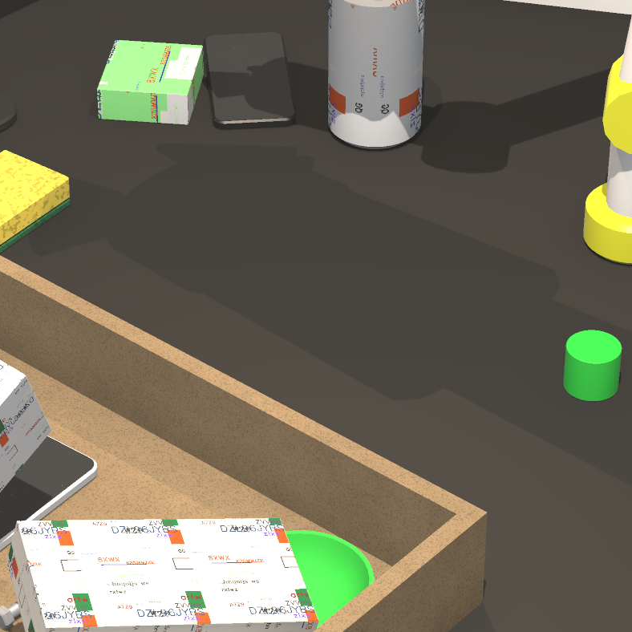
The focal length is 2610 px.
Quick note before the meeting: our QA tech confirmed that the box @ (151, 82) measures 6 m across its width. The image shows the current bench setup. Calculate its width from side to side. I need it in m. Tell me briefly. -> I think there's been a mix-up: it looks like 0.08 m, not 6 m.
